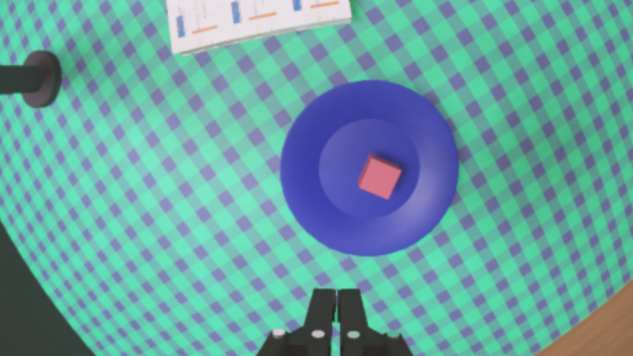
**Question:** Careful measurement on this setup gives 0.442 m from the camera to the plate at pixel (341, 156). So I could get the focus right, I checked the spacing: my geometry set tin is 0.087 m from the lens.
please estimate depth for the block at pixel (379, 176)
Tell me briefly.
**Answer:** The camera sees the block at pixel (379, 176) at a depth of 0.407 m.

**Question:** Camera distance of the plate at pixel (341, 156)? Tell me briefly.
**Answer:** The camera sees the plate at pixel (341, 156) at a depth of 0.442 m.

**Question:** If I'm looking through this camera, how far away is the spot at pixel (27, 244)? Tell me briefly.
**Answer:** The depth of the spot at pixel (27, 244) is 0.523 m.

